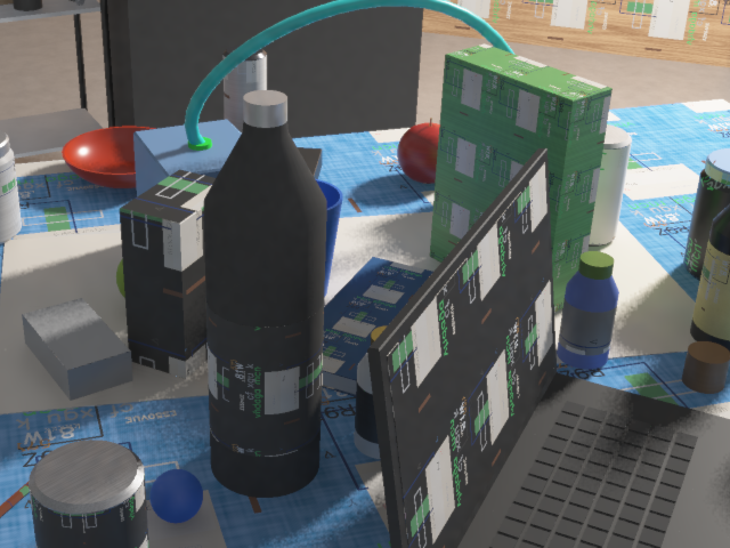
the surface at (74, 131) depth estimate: 263 centimetres
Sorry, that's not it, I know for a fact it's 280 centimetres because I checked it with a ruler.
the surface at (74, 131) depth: 280 centimetres
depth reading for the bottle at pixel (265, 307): 88 centimetres
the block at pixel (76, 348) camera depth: 108 centimetres
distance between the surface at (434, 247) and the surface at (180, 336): 36 centimetres
